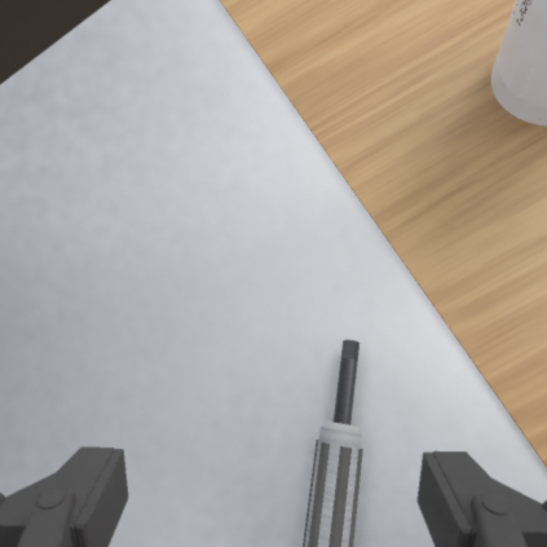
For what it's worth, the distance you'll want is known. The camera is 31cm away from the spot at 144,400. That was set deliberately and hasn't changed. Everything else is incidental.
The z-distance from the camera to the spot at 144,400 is 31cm.
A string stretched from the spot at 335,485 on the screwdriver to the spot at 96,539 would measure 17cm.
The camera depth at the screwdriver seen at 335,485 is 24cm.
